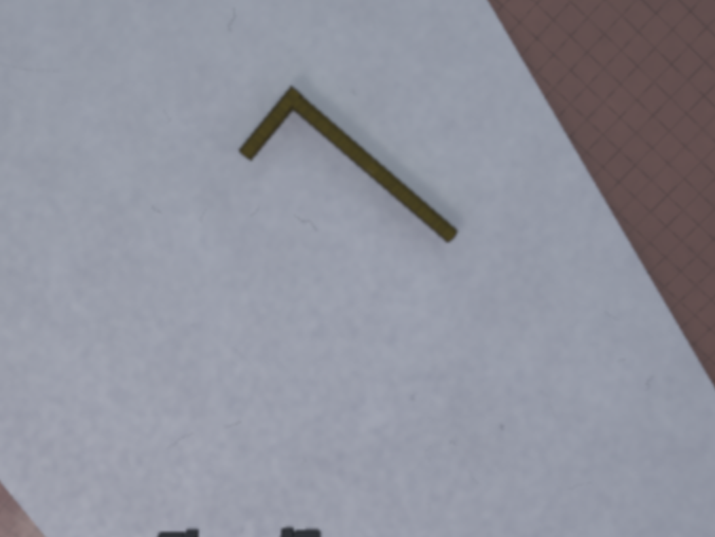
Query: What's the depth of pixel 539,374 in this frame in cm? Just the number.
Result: 29.3
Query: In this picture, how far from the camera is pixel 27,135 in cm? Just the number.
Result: 27.6
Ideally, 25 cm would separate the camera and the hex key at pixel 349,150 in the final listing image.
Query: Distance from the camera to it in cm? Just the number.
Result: 26.8
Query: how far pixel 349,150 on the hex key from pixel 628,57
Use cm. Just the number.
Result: 10
